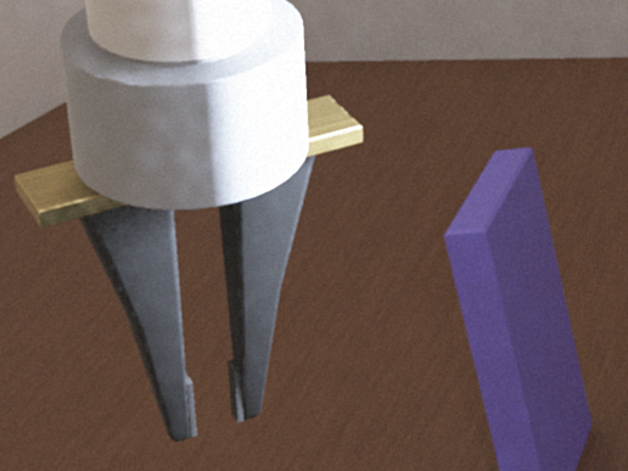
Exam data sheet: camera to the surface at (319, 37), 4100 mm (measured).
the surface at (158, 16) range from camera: 494 mm.
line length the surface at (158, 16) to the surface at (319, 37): 3626 mm.
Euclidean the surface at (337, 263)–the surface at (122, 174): 2535 mm.
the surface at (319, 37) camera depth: 4100 mm.
